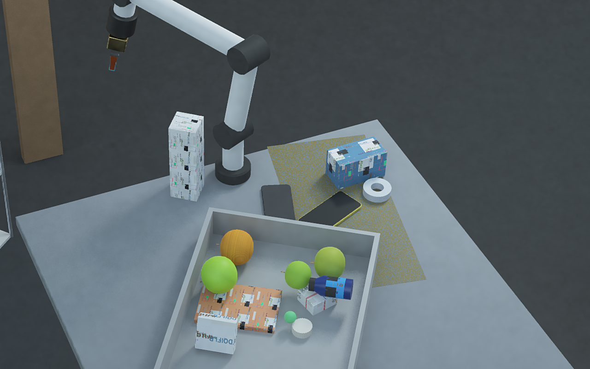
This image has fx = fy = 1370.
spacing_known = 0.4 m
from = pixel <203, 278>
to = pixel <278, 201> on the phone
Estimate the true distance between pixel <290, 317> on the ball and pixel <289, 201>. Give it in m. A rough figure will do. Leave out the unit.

0.4

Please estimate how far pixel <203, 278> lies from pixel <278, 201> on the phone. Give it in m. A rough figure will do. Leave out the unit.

0.4

